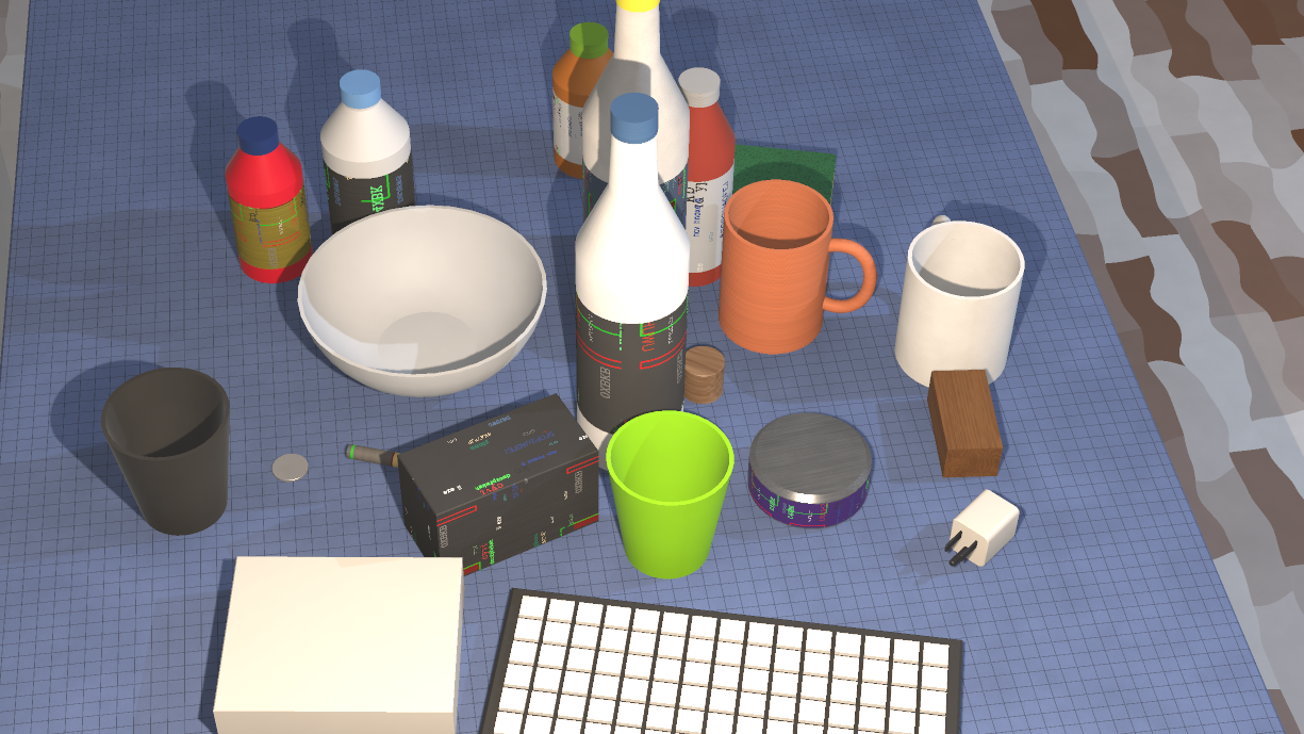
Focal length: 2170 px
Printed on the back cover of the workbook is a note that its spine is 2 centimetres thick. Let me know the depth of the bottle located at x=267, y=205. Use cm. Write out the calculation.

True size ≈ 5.6 cm
Endpoints: (230, 205), (304, 194)
Apparent size = sqrt((304 - 230)^2 + (205 - 194)^2) = 75 px
Distance from the camera = focal length * true size / apparent size = 2170 * 5.6 / 75 = 162.0 cm
